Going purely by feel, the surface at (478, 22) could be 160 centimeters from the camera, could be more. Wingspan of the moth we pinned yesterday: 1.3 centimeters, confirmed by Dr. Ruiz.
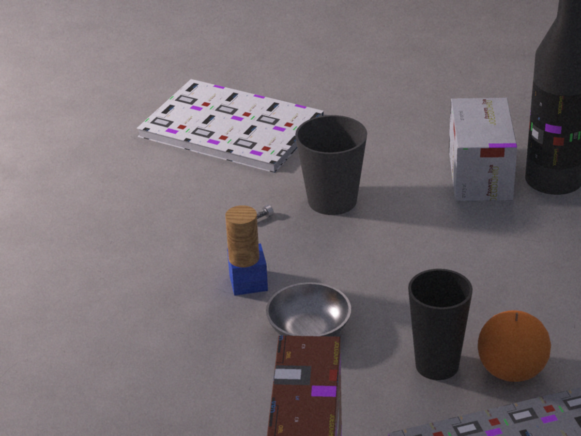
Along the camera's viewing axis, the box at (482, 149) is 170 centimeters out.
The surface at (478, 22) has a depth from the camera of 214 centimeters.
